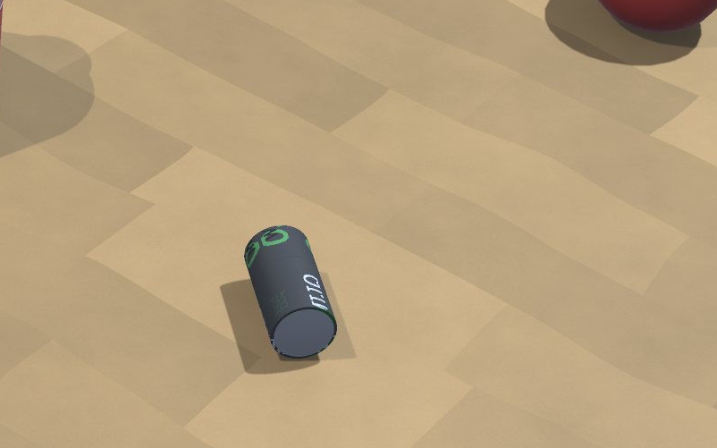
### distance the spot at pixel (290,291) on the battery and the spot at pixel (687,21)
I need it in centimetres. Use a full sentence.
In the real scene, the spot at pixel (290,291) on the battery and the spot at pixel (687,21) are separated by 29.3 cm, point to point.

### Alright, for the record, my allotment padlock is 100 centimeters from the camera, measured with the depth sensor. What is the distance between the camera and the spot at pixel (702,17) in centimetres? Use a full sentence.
Measured from the camera, the spot at pixel (702,17) is 122.1 cm away.

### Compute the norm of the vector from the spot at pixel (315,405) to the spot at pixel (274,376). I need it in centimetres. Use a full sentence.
As the crow flies, the spot at pixel (315,405) to the spot at pixel (274,376) is 2.1 cm.

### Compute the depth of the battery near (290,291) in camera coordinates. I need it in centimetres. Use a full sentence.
The battery near (290,291) sits 101.6 cm from the camera.

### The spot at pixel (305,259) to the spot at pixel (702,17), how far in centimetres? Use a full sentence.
The segment joining the spot at pixel (305,259) and the spot at pixel (702,17) has a length of 28 cm.

